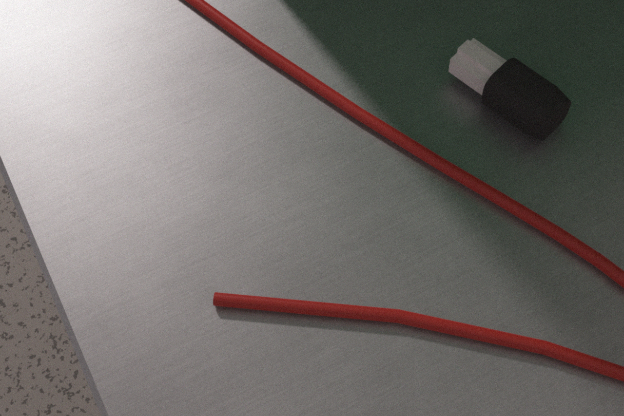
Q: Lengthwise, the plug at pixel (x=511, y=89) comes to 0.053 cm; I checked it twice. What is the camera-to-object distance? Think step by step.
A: 0.053 cm can't be right, so I'll go by the picture.
True span: about 4.0 cm
Edges: (457, 50), (560, 124)
Apparent span = sqrt((560 - 457)^2 + (124 - 50)^2) = 127 px
Focal length: about 940 px
Distance = focal length * true span / apparent span = 940 * 4.0 / 127 = 29.6 cm
